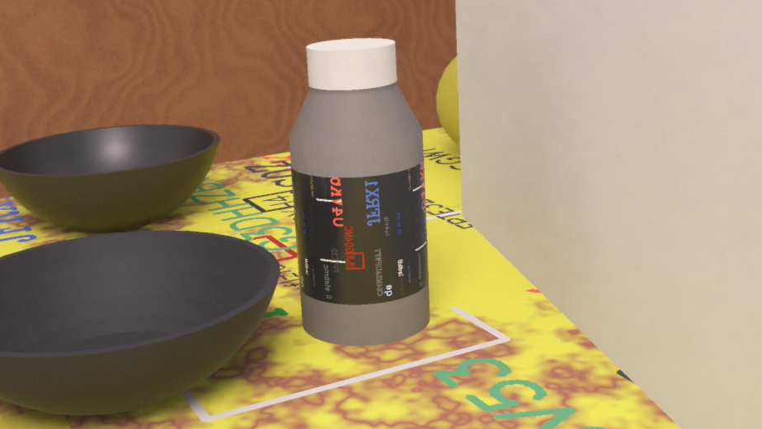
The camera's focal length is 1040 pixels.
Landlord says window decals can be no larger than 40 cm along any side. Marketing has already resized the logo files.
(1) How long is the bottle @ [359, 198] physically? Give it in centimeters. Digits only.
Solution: 10.3
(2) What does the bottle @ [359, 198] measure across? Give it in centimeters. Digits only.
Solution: 4.5
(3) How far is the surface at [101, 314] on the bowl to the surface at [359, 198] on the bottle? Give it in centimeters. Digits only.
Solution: 10.5
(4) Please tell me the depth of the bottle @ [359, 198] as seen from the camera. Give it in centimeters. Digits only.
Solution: 34
